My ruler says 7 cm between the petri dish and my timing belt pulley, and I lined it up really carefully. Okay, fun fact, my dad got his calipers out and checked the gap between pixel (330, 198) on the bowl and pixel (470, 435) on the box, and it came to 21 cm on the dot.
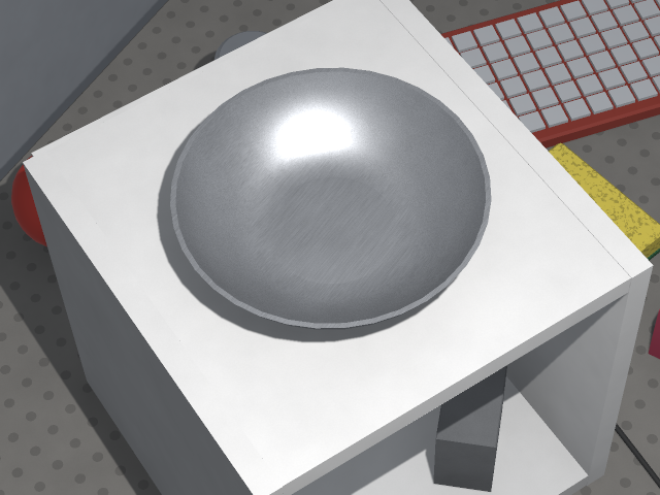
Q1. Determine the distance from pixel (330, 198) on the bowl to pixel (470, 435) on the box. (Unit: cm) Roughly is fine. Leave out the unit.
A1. 21

